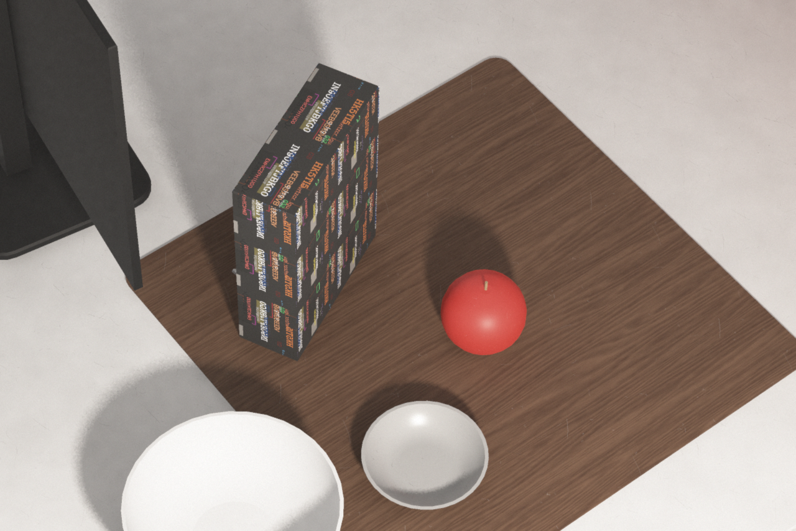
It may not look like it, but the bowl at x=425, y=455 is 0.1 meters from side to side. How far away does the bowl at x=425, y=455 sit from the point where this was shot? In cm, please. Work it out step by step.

Physical size ~ 10.0 cm (your figure)
Edges: (361, 455), (488, 455)
Size in the image = 488 - 361 = 127 px
Focal length ~ 2410 px
Distance = focal length * physical size / size in the image = 2410 * 10.0 / 127 = 189.8 cm
